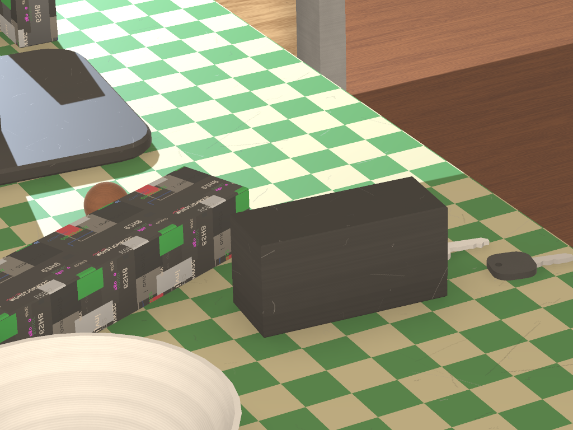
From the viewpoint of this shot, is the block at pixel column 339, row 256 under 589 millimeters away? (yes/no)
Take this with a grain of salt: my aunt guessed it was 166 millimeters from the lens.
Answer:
no
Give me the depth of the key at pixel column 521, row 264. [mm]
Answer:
1204
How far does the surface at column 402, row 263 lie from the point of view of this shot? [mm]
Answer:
1161
